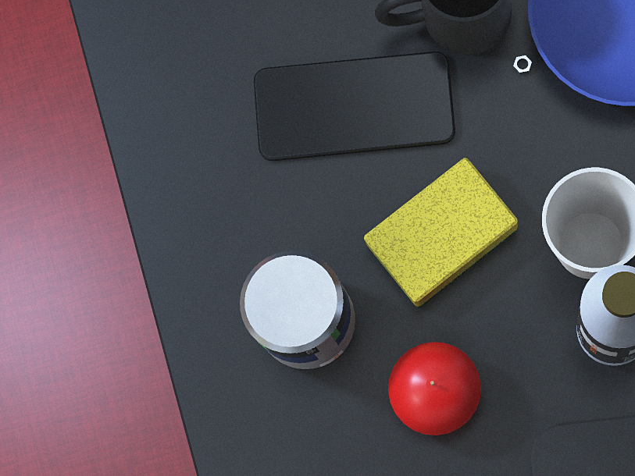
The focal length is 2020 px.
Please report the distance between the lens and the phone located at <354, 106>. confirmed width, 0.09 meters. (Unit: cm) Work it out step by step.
Real span = 9.0 cm (from the question)
Opposite edges: (349, 59), (358, 152)
Apparent span = √((358 − 349)² + (152 − 59)²) = 93 px
Distance = focal length × real span / apparent span = 2020 × 9.0 / 93 = 195.5 cm
